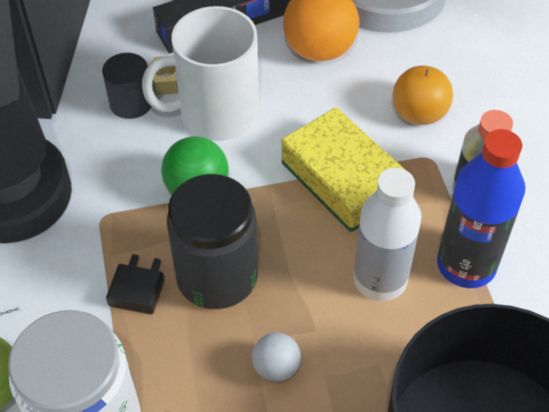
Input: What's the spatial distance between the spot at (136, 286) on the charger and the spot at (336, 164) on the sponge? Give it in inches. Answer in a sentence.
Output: My estimate is 9 inches.
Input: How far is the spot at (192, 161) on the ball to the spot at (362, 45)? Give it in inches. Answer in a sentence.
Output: The distance is about 11.4 inches.
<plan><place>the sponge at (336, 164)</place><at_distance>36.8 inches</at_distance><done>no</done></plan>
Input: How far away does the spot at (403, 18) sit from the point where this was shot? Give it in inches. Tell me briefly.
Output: 41.7 inches.
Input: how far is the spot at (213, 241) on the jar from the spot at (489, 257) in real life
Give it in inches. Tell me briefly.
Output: About 9.9 inches.
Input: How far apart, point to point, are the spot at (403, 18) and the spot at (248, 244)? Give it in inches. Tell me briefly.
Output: Around 15.5 inches.
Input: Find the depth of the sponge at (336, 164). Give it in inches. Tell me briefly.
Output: Close to 36.2 inches.
